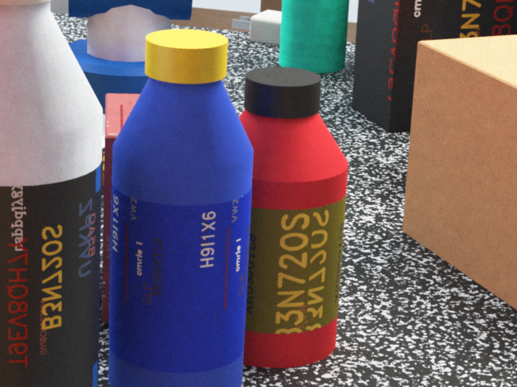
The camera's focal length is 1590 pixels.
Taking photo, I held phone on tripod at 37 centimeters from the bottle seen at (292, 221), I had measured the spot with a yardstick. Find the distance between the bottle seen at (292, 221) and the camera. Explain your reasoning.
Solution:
Distance from the camera = 37.0 cm (given)
Answer: 37.0 cm
